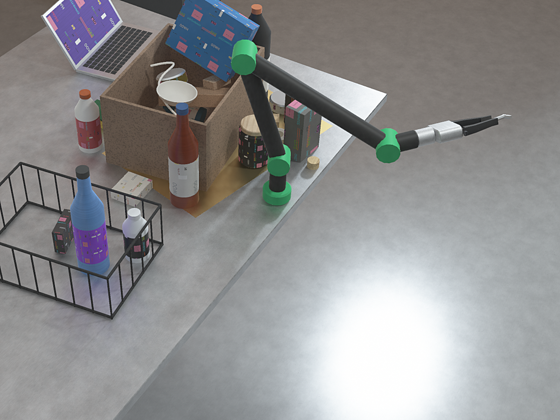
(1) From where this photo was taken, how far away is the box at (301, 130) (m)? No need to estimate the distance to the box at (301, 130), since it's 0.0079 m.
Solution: That 0.0079 m doesn't fit this picture. I'd estimate 2.45 m.
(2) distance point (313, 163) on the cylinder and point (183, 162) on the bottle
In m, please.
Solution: About 0.41 m
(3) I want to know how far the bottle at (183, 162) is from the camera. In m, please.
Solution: About 2.25 m
